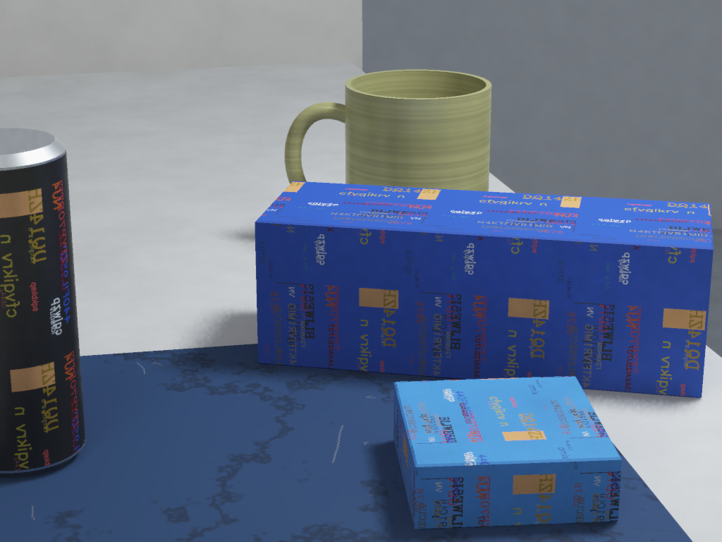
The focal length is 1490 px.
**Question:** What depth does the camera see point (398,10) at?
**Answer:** 339.3 cm

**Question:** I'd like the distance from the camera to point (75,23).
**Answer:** 137.2 cm

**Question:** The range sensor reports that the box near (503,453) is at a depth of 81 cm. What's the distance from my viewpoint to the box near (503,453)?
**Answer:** 81 cm

